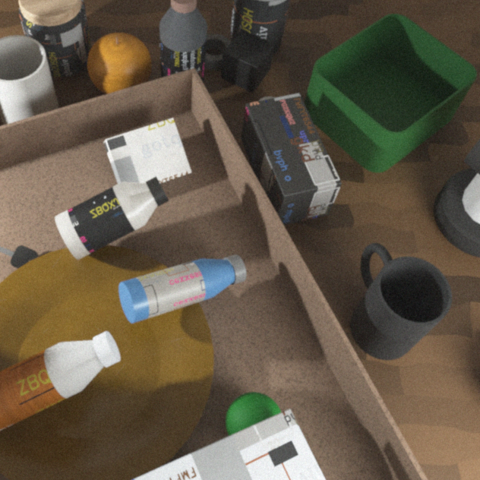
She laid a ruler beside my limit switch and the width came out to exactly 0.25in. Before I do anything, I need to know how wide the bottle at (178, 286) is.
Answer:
1.6in
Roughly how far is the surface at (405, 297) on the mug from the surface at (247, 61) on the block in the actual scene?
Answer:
13.9in
